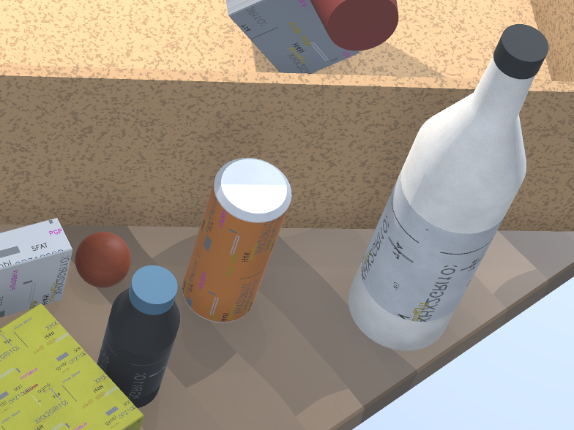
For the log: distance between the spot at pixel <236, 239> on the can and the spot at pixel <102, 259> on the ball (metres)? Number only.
0.11
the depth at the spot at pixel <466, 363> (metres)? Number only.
2.52
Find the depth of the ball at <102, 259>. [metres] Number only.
1.36
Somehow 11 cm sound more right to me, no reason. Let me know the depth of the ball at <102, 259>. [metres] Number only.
1.36
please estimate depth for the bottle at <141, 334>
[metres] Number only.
1.26
